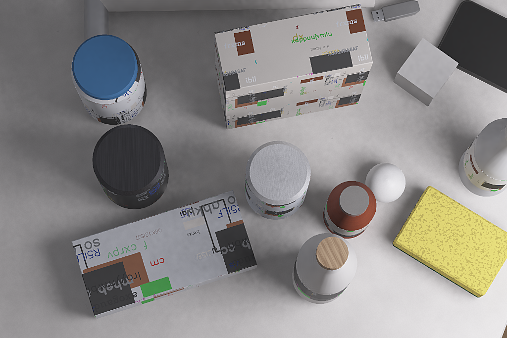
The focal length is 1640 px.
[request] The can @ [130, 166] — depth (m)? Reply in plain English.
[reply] The depth is 1.67m.
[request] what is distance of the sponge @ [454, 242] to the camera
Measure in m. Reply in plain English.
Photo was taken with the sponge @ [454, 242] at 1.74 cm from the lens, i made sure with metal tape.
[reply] That 1.74 cm doesn't fit this picture. I'd estimate 1.74m.
